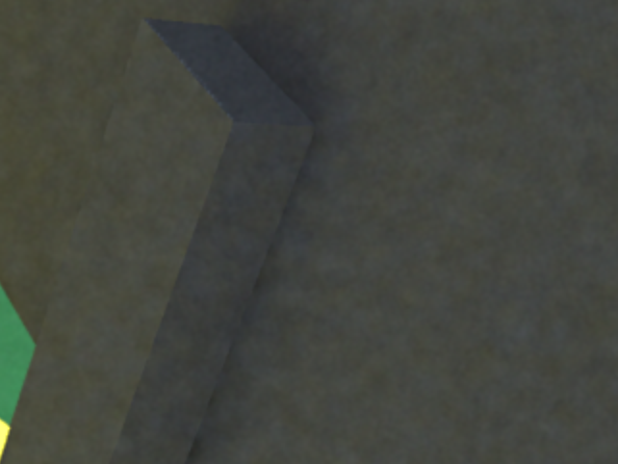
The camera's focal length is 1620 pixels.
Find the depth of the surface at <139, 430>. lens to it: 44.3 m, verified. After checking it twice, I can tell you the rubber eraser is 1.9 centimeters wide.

That 44.3 m doesn't fit this picture. I'd estimate 44.3 centimeters.

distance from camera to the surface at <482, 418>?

36.2 centimeters

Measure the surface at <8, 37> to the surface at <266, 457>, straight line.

20.7 centimeters

